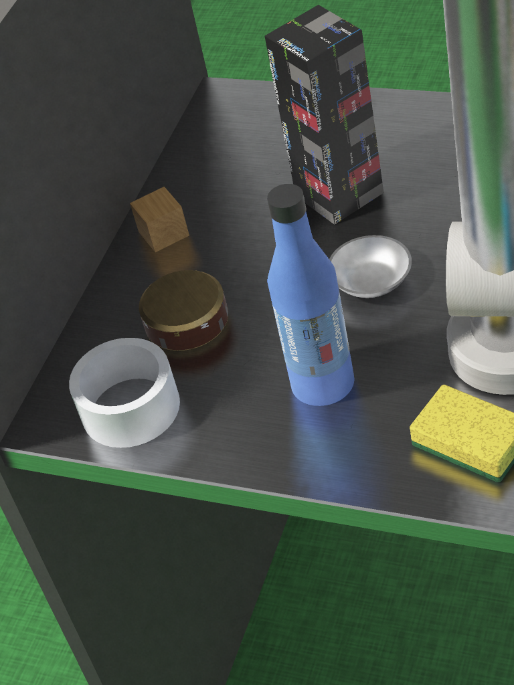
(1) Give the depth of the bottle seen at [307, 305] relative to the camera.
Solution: Measured from the camera, the bottle seen at [307, 305] is 1207mm away.
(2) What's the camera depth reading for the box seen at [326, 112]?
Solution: The camera is separated from the box seen at [326, 112] by 1373mm.
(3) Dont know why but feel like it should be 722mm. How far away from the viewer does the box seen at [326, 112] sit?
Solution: The range from the camera to the box seen at [326, 112] is 1373mm.
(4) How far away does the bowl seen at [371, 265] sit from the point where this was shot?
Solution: The range from the camera to the bowl seen at [371, 265] is 1412mm.
